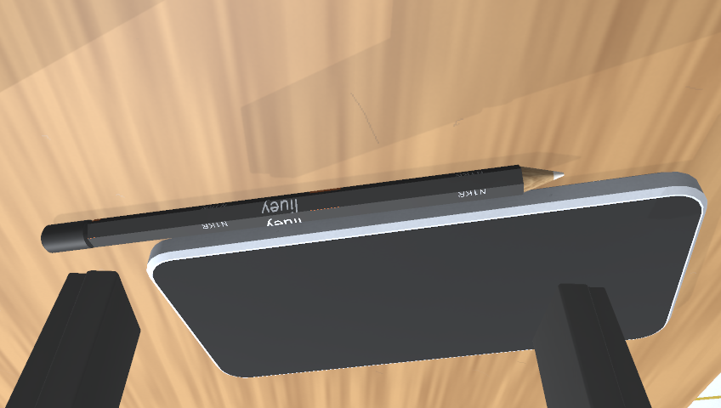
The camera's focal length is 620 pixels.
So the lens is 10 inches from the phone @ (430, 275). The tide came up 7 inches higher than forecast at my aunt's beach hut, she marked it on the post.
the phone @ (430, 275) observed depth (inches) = 10
